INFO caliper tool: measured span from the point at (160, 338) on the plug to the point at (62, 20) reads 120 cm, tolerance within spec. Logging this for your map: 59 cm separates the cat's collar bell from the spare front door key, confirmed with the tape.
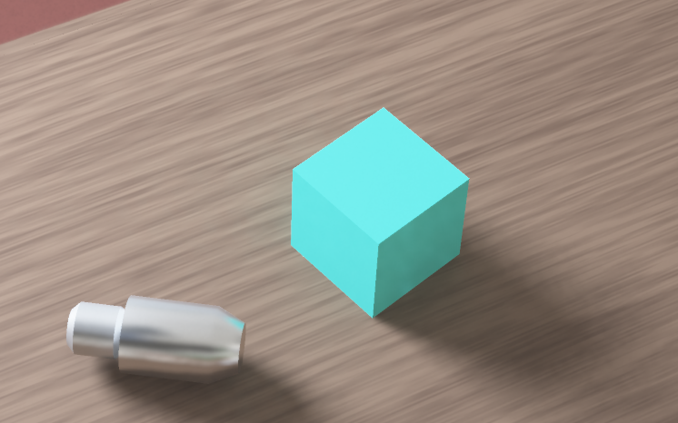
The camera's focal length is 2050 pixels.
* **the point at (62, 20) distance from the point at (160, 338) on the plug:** 120 cm
